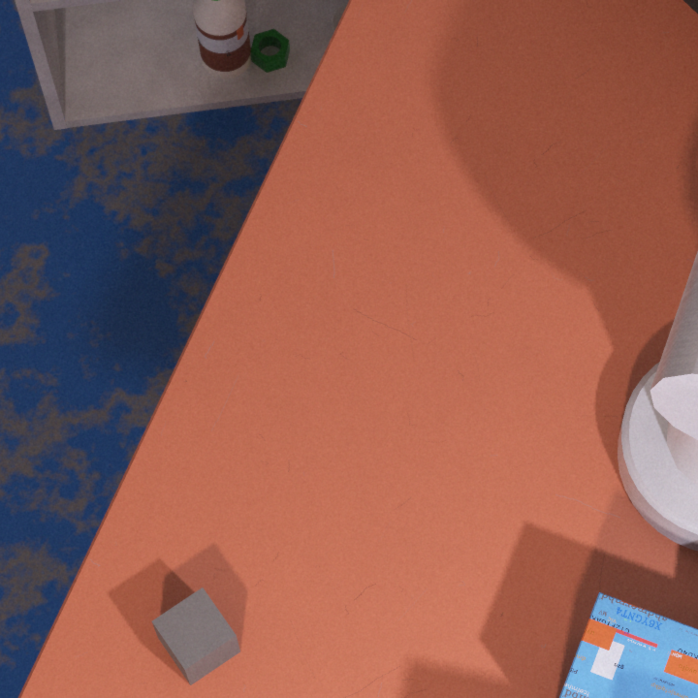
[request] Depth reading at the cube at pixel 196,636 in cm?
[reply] Close to 122cm.
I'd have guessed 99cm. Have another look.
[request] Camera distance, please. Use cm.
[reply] The cube at pixel 196,636 sits about 122cm away.
